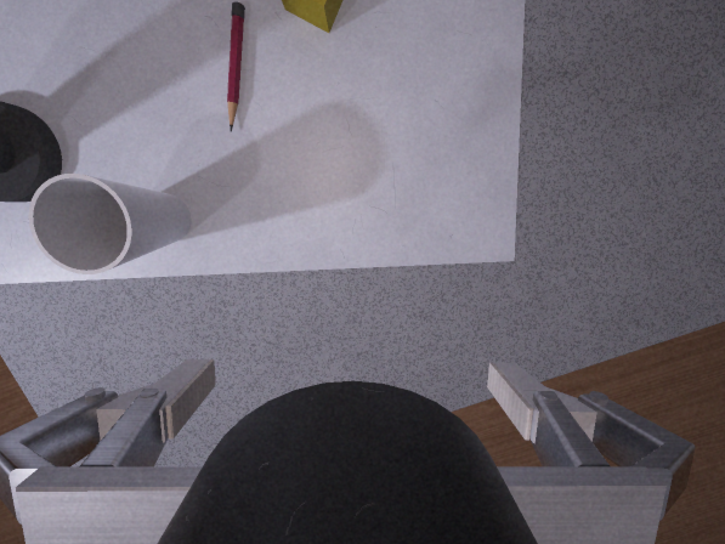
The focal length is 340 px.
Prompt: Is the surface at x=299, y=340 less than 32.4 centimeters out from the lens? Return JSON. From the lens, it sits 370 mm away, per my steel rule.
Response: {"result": false}

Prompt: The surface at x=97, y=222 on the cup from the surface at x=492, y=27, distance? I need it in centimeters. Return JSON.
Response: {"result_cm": 39.1}

